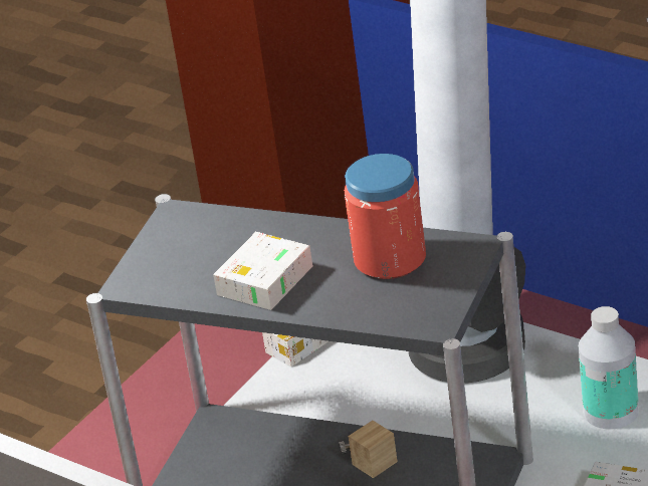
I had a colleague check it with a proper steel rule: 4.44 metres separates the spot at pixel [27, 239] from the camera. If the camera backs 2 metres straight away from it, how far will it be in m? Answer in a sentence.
That comes to 6.44 metres.
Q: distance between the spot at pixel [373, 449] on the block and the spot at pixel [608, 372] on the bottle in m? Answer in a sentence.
The spot at pixel [373, 449] on the block and the spot at pixel [608, 372] on the bottle are 0.28 metres apart.
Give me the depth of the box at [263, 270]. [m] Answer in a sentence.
Measured from the camera, the box at [263, 270] is 2.54 metres away.
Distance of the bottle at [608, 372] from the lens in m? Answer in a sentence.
Measured from the camera, the bottle at [608, 372] is 2.75 metres away.
